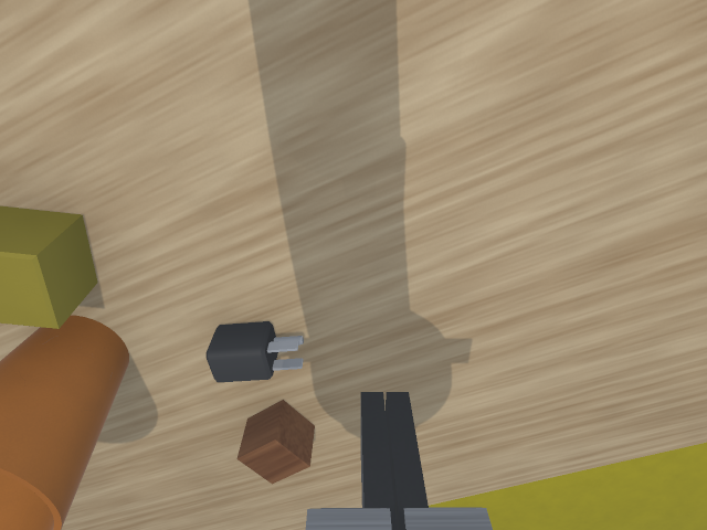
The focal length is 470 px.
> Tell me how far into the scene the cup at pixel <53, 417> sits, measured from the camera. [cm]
20.5 cm
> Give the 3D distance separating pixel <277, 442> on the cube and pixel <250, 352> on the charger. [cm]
6.4 cm
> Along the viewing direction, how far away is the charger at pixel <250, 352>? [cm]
23.5 cm
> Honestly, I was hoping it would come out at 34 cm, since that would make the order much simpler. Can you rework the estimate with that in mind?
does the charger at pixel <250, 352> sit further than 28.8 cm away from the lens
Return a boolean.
False
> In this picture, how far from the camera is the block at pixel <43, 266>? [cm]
19.6 cm
